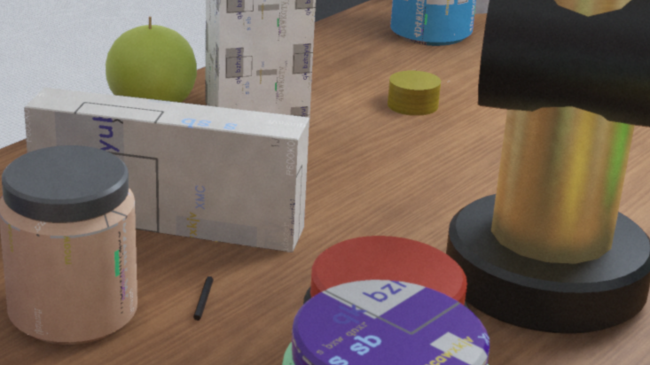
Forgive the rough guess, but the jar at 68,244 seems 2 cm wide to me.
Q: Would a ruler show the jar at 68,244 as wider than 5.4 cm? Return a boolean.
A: true
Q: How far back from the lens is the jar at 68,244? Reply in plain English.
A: About 66.7 cm from the camera.
